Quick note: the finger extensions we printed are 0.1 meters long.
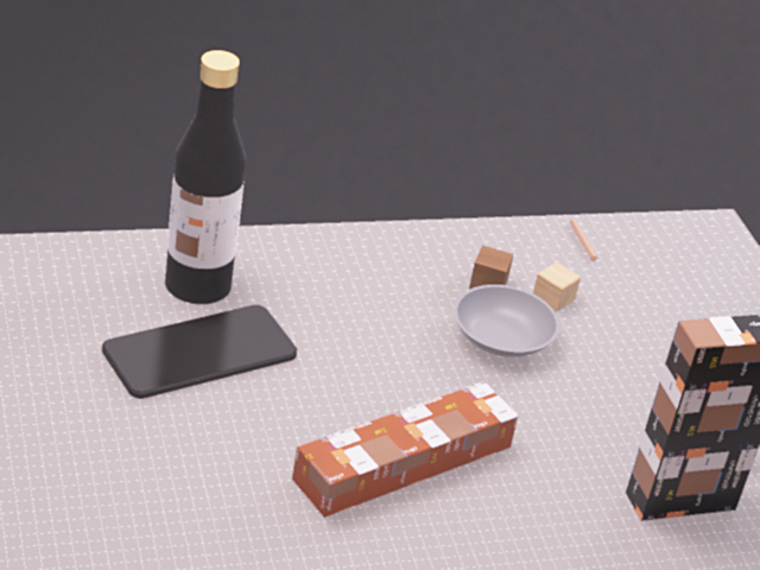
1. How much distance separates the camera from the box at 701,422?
1.36 meters.
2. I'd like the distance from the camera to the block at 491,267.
1.61 meters.
